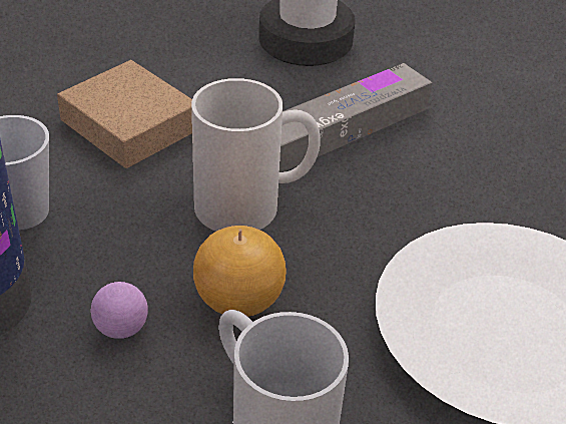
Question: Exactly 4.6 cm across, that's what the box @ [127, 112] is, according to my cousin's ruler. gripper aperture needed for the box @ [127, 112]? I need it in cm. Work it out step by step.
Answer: True size = 4.6 cm (from the question)
There's nothing to calculate: the width is 4.6 cm.
